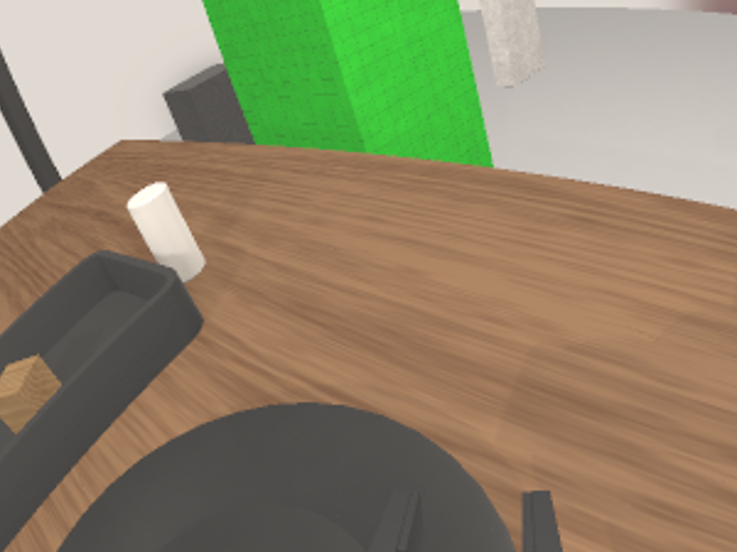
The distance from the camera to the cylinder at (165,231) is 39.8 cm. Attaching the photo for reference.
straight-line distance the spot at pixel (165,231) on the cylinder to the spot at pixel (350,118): 108.6 cm
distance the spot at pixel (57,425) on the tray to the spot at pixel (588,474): 27 cm
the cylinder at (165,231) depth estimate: 39.8 cm
